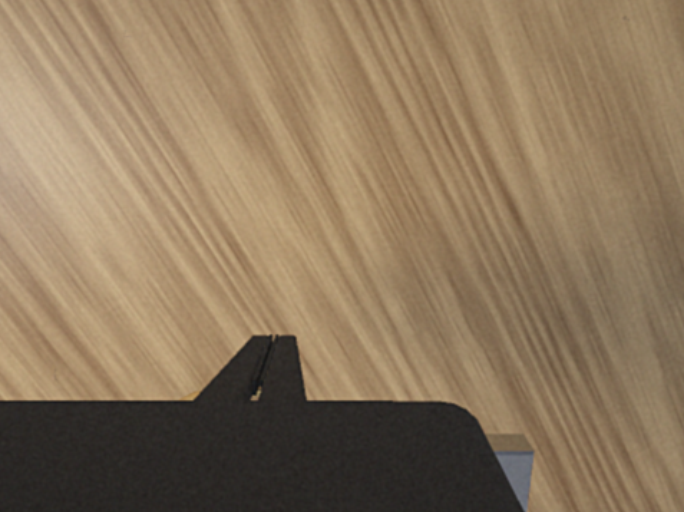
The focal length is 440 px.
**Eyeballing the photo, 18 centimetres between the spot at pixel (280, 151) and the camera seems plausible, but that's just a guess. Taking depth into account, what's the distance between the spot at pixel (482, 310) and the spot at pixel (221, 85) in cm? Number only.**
13.3

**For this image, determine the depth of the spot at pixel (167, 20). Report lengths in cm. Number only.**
15

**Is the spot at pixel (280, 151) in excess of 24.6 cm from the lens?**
no

